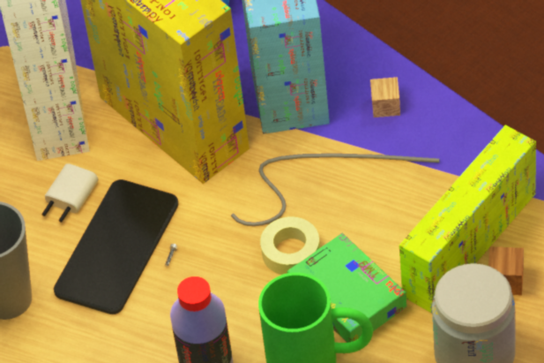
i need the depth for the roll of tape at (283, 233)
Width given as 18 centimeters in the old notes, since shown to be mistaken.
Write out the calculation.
True span ~ 6.0 cm
Edge pixels: (263, 260), (310, 223)
Span in pixels = sqrt((310 - 263)**2 + (260 - 223)**2) = 60 px
Focal length ~ 2610 px
Distance from the camera = focal length * true span / span in pixels = 2610 * 6.0 / 60 = 261.0 cm
